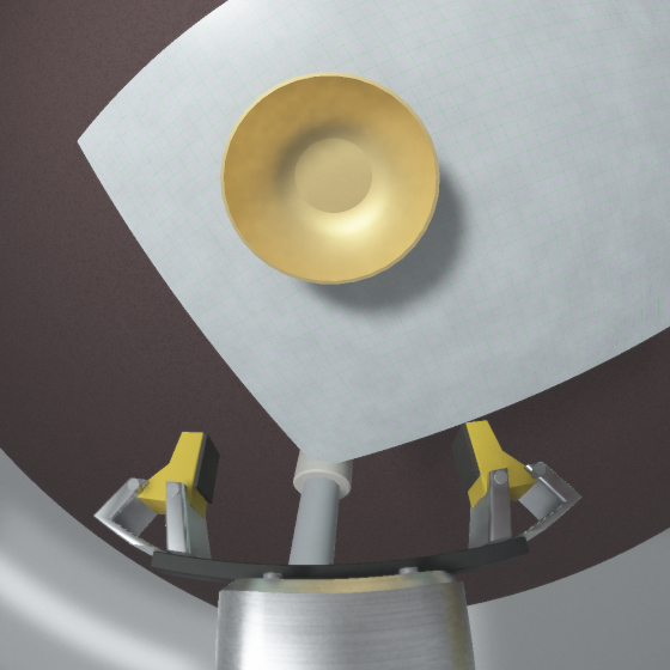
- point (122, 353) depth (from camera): 55.3 inches
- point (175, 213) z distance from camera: 12.5 inches
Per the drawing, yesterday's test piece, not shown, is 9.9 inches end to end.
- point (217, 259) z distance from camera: 13.4 inches
